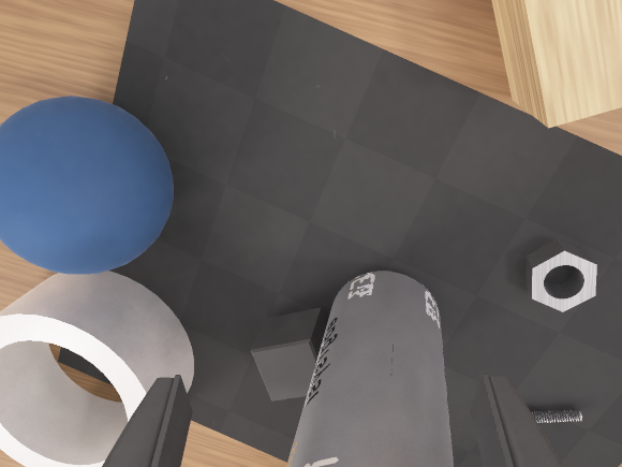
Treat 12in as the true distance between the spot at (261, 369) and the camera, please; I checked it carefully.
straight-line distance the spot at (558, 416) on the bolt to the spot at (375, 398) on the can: 7.2in
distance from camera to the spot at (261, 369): 12in
